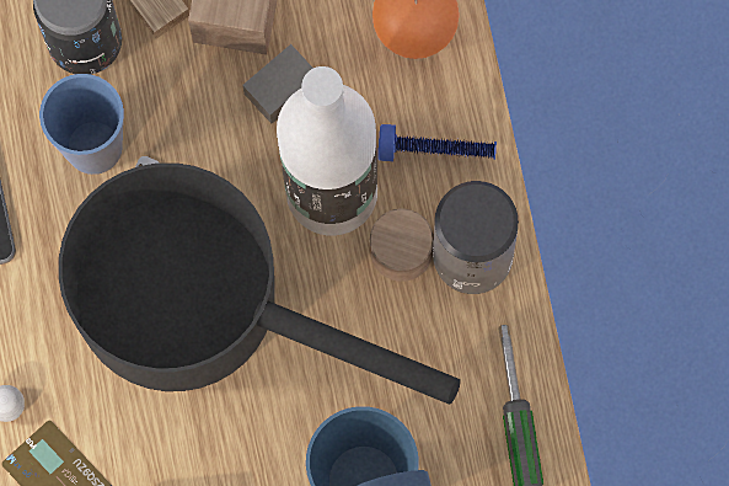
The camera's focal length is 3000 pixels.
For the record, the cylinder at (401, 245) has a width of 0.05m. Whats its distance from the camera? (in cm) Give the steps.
True span = 5.0 cm (given)
Edges: (370, 244), (433, 244)
Span in the image = 433 − 370 = 63 px
Distance from the camera = focal length × true span ÷ span in the image = 3000 × 5.0 ÷ 63 = 238.1 cm
